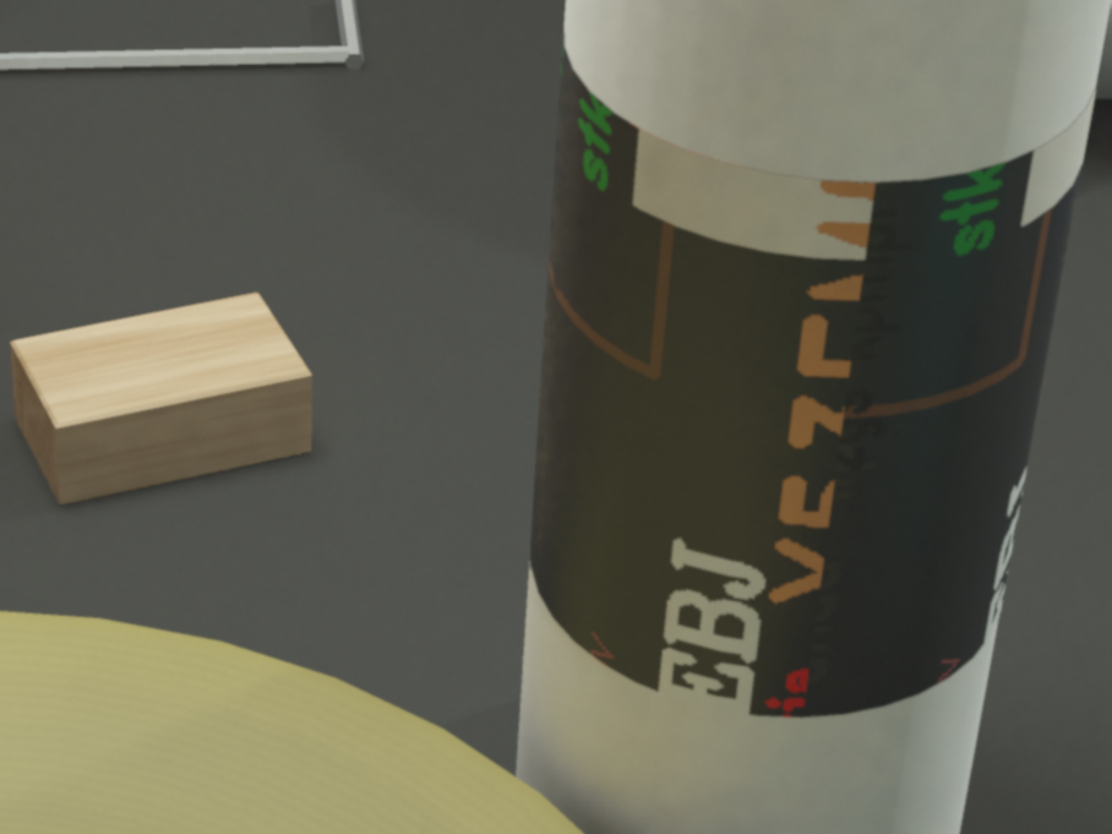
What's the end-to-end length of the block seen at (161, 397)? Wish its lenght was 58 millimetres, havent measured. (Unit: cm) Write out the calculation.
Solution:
Depth ≈ 48.1 cm
Opposite edges: (20, 426), (307, 368)
Span in the image = √((307 − 20)² + (426 − 368)²) = 293 px
Focal length ≈ 3140 px
Physical span = depth × span in the image ÷ focal length = 48.1 × 293 ÷ 3140 = 4.5 cm
